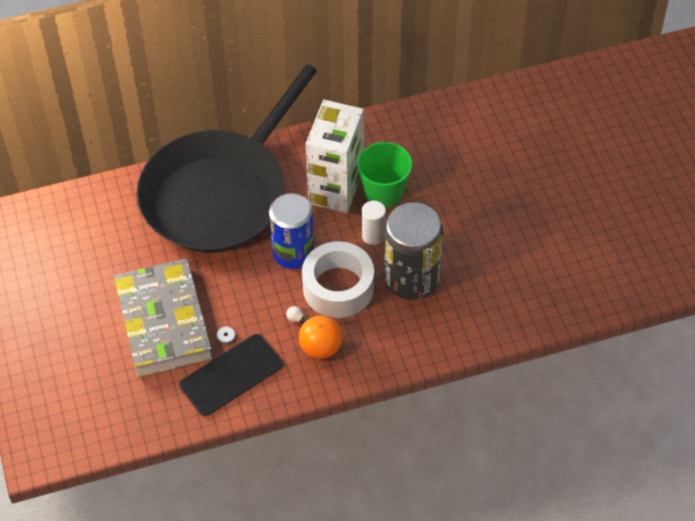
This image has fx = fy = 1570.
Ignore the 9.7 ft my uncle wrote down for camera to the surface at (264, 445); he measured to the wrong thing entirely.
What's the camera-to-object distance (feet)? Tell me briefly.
It's 9.9 ft away.
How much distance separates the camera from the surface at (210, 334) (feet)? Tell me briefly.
The depth is 8 ft.
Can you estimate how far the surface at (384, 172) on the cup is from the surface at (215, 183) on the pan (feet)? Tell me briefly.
0.9 ft
